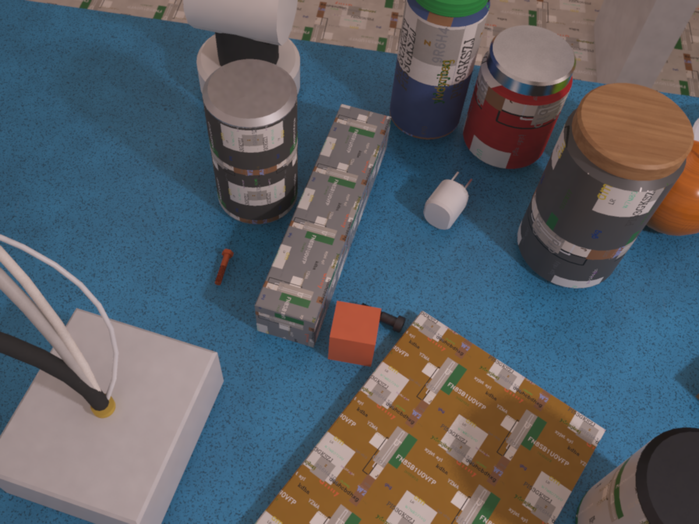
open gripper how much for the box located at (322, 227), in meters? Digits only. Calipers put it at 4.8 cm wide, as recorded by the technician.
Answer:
0.048
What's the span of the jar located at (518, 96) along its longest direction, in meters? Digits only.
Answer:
0.116
